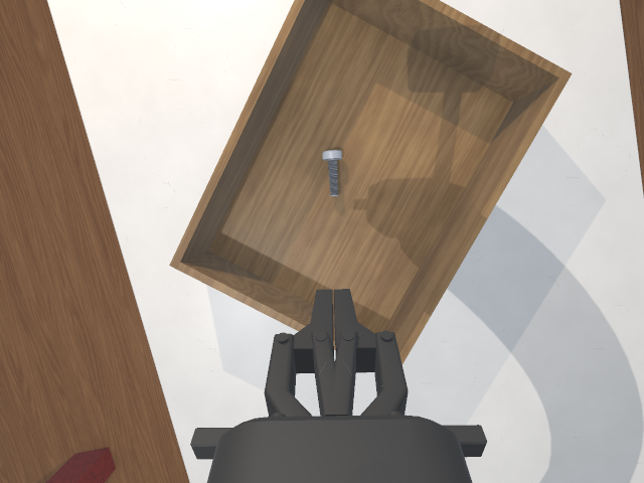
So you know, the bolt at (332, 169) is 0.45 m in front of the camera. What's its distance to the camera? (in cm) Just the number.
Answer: 45
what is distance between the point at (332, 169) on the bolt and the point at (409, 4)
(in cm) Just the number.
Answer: 19.3
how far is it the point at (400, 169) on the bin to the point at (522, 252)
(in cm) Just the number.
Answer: 20.2
